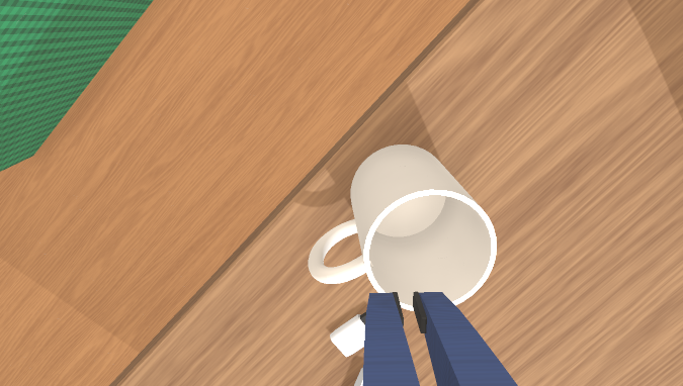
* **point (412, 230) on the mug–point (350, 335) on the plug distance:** 9.6 cm
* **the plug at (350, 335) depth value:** 41.1 cm
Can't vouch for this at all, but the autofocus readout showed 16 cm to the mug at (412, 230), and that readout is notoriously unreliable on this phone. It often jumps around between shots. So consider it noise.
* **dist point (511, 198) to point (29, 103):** 87.4 cm
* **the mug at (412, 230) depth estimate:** 39.4 cm
